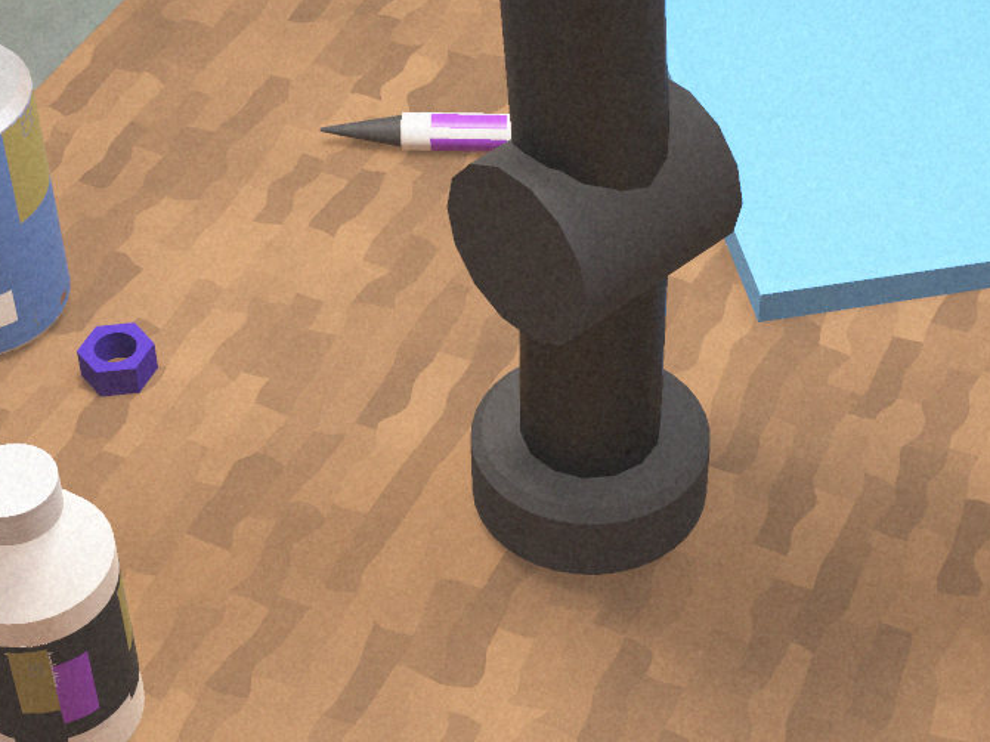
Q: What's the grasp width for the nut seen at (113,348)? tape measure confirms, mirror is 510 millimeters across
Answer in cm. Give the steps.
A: Distance ≈ 86.5 cm
Edge pixels: (78, 363), (156, 355)
Size in pixels = √((156 - 78)² + (363 - 355)²) = 78 px
Focal length ≈ 2250 px
Physical size = distance × size in pixels / focal length = 86.5 × 78 / 2250 = 3.0 cm
